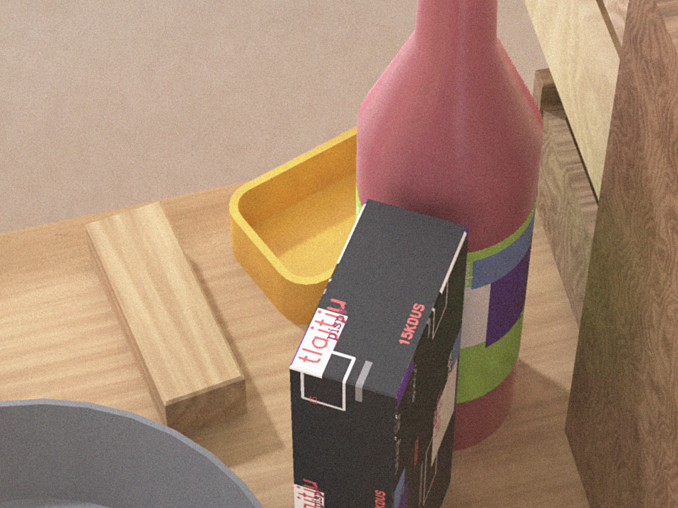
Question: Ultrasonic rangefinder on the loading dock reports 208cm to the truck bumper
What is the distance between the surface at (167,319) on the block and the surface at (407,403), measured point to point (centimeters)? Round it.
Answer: I'd say 22cm.

